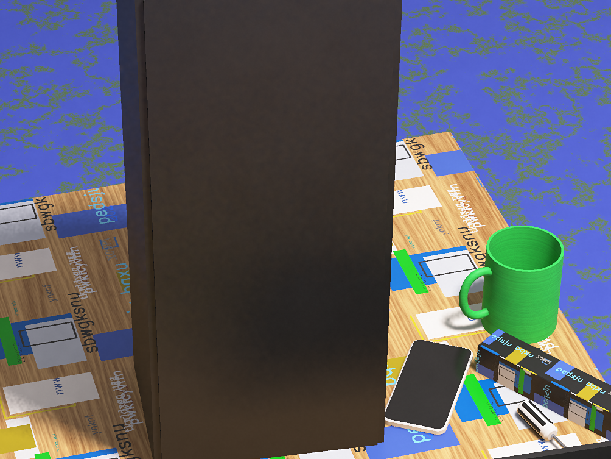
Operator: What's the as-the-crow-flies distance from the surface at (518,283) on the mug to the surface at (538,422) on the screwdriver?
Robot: Roughly 0.17 m.
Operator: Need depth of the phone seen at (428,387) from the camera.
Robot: Roughly 2.49 m.
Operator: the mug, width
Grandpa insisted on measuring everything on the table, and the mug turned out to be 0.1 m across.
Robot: 0.1 m.
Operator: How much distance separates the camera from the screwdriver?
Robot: Roughly 2.32 m.
